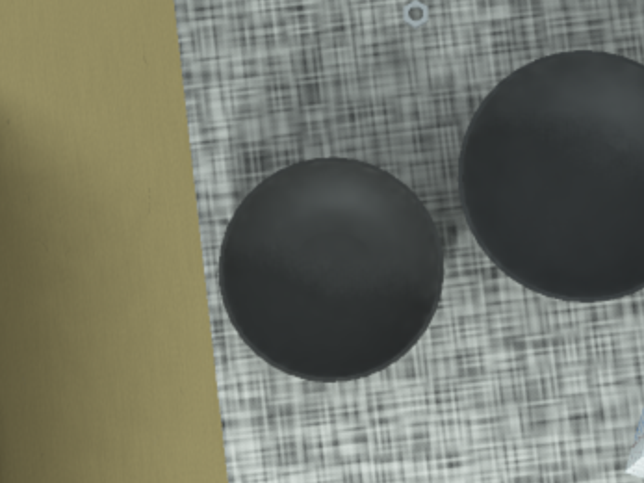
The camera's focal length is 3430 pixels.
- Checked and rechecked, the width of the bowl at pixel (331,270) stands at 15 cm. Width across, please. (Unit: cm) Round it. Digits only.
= 15
